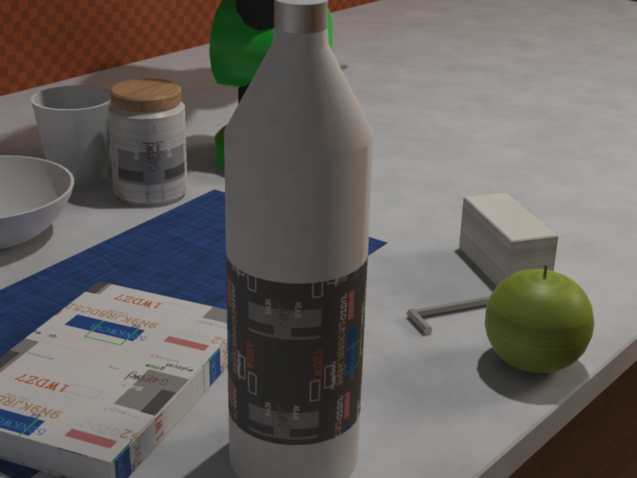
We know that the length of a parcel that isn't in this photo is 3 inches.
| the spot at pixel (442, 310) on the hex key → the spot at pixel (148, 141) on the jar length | 14 inches |
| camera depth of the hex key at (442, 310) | 35 inches |
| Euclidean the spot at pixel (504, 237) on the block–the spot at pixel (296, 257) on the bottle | 14 inches |
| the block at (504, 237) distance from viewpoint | 36 inches |
